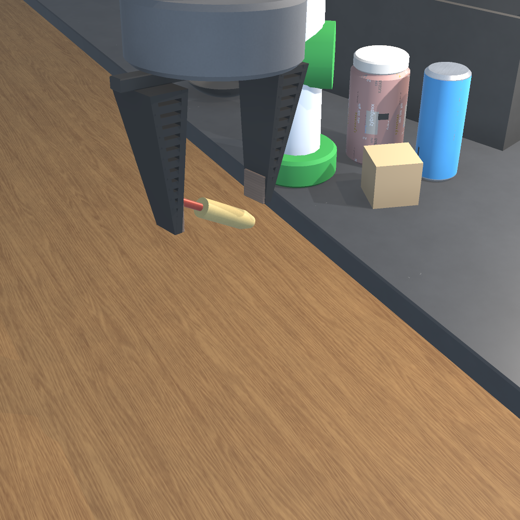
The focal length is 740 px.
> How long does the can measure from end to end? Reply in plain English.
It comes to about 140 millimetres.
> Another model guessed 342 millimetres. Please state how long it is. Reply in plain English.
Roughly 140 millimetres.
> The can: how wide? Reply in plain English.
Somewhere near 51 millimetres.
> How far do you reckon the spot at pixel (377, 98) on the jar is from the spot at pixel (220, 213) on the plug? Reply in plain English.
Just about 554 millimetres.
